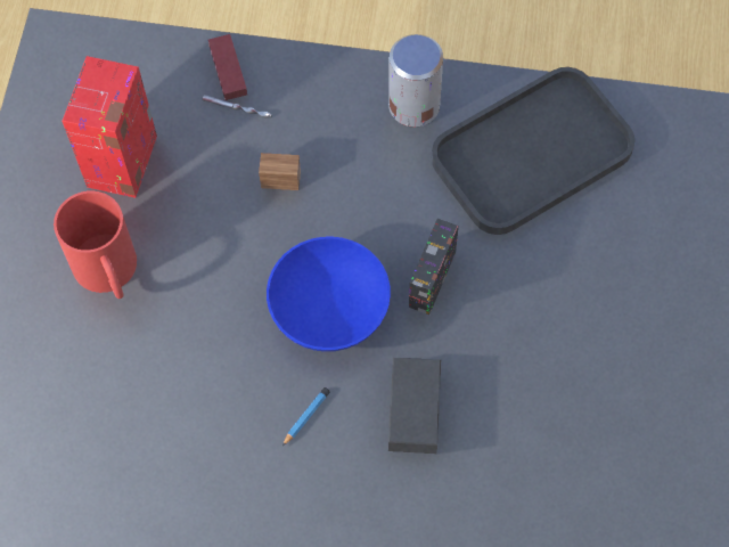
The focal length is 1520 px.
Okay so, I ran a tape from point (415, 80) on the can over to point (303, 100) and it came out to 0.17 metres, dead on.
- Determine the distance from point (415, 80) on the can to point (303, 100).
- 0.17 metres
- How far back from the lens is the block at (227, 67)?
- roughly 1.78 metres
